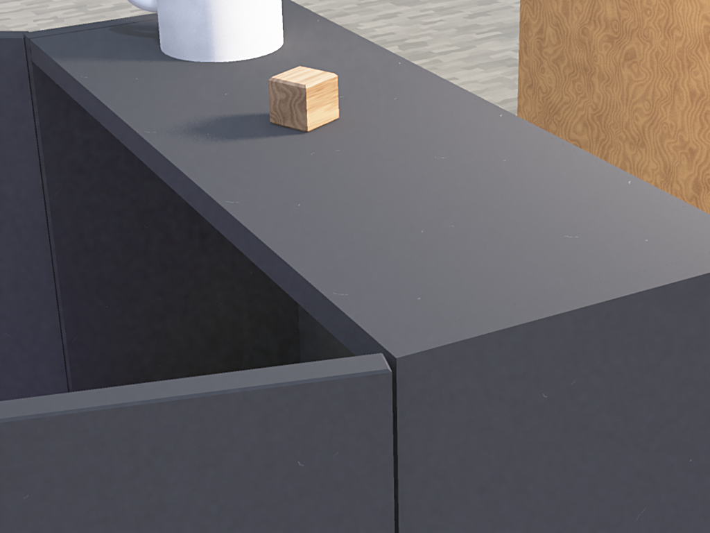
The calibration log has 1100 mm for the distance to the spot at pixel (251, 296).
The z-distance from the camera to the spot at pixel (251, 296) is 1100 mm.
